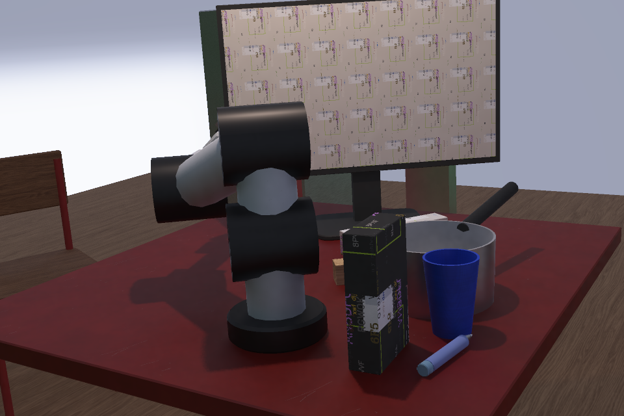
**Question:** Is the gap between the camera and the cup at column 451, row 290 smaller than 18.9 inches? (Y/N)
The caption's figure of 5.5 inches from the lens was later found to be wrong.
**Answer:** N

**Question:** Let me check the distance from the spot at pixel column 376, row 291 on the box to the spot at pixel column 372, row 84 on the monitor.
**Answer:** About 26.8 inches

